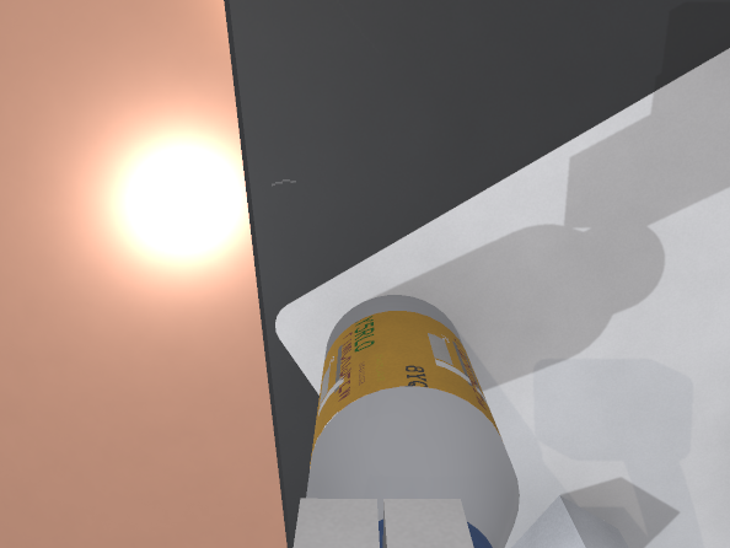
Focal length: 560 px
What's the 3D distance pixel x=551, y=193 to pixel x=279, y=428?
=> Measured in 3D, the distance from pixel x=551, y=193 to pixel x=279, y=428 is 0.127m.
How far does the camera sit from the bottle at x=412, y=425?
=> The range from the camera to the bottle at x=412, y=425 is 0.12m.
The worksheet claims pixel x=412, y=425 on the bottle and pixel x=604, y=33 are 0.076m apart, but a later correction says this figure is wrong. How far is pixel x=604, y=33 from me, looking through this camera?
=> The range from the camera to pixel x=604, y=33 is 0.169m.
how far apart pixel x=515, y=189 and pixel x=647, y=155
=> The segment joining pixel x=515, y=189 and pixel x=647, y=155 has a length of 0.041m.
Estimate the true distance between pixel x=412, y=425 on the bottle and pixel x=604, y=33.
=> Measured in 3D, the distance from pixel x=412, y=425 on the bottle to pixel x=604, y=33 is 0.13m.
